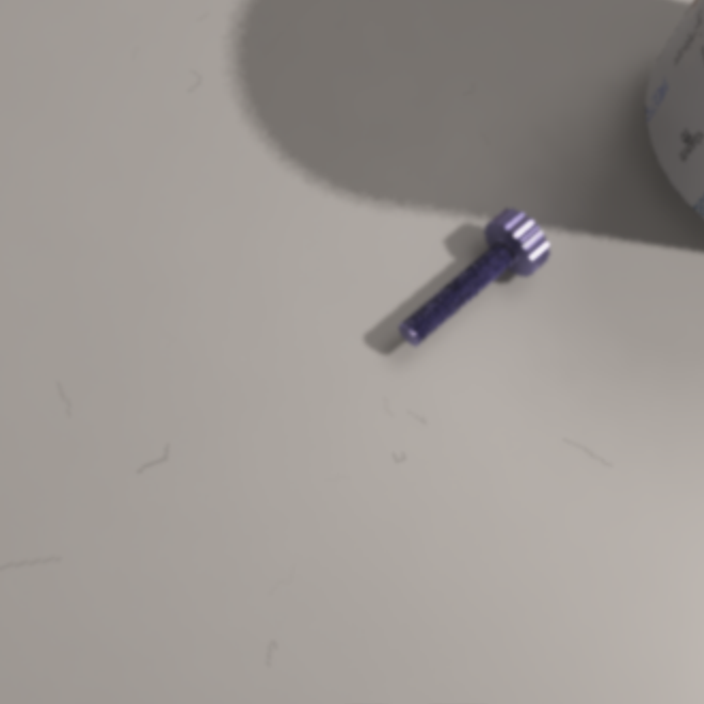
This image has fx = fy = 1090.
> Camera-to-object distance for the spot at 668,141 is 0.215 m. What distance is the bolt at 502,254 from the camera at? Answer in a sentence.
It's 0.206 m away.
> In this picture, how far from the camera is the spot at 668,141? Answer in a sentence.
It's 0.215 m, as stated.
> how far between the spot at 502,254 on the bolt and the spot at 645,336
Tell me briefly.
Straight line: 0.034 m.
